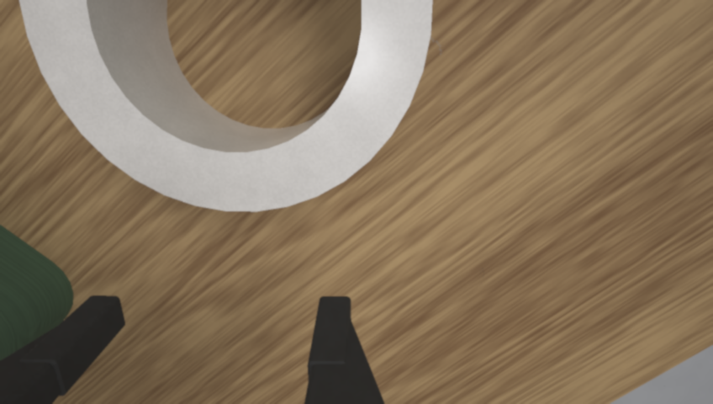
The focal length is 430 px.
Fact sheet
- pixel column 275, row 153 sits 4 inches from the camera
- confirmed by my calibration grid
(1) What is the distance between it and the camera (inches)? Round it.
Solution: I'll go with the given 4 inches.
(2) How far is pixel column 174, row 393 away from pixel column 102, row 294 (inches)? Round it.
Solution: Straight line: 2 inches.
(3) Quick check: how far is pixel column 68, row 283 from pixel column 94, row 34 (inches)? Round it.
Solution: 4 inches
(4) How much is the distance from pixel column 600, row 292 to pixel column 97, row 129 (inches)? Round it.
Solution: 6 inches
